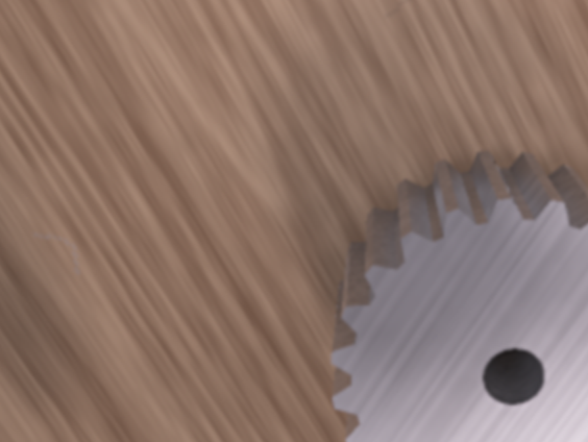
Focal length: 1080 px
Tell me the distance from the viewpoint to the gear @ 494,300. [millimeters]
approximately 109 mm
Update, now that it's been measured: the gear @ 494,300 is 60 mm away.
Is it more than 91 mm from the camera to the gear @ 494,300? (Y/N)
N
